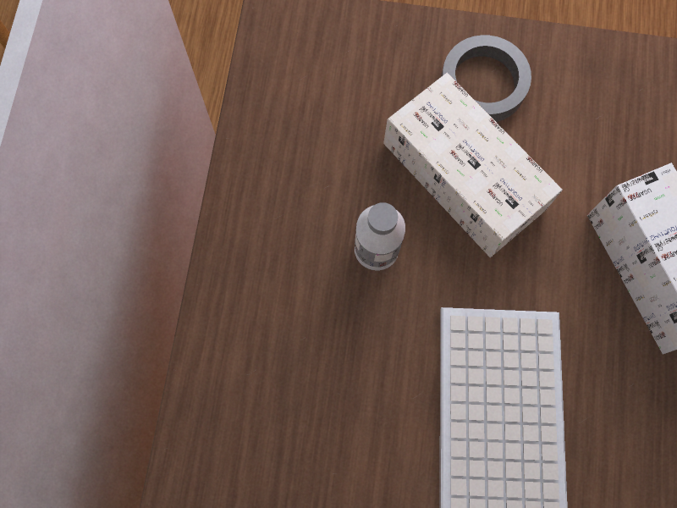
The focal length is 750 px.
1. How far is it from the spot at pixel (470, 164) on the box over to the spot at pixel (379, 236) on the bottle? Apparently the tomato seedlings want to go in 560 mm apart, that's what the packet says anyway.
Approximately 140 mm.
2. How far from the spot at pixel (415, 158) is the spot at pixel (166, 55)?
Approximately 435 mm.
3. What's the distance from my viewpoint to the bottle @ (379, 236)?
Approximately 764 mm.
